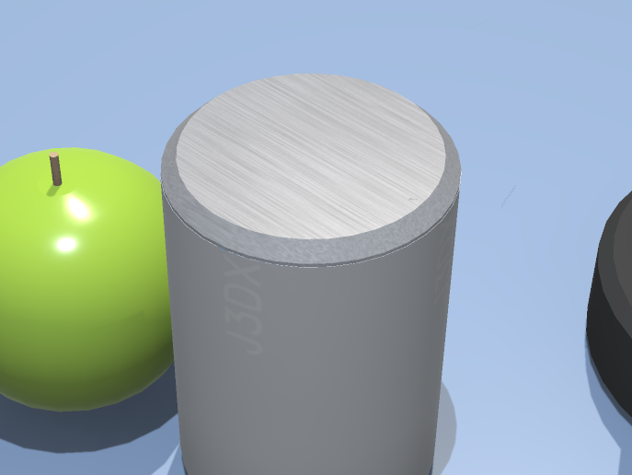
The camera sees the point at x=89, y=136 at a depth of 557 mm.
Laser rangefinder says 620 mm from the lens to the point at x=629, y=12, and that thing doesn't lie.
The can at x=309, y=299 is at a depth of 353 mm.
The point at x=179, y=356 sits 397 mm from the camera.
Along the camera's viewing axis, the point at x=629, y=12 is 620 mm out.
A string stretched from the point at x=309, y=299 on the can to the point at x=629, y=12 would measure 315 mm.
